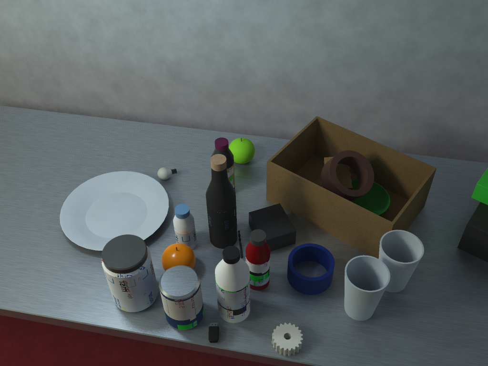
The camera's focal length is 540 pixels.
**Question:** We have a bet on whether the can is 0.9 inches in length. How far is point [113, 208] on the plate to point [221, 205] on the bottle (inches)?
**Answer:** approximately 12.2 inches

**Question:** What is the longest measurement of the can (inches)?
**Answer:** approximately 4.9 inches

